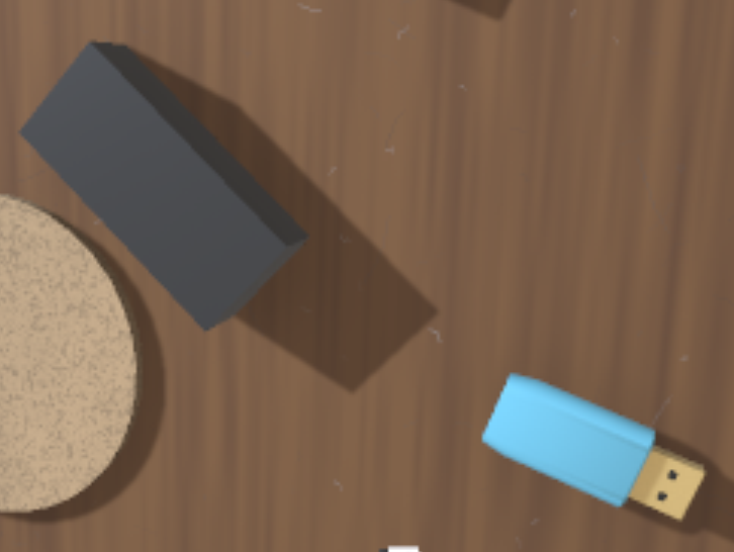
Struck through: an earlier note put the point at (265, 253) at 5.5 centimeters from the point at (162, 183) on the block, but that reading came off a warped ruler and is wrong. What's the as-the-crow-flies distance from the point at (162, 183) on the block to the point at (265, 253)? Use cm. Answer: Around 2.9 cm.
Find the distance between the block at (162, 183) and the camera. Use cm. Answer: Around 23.7 cm.
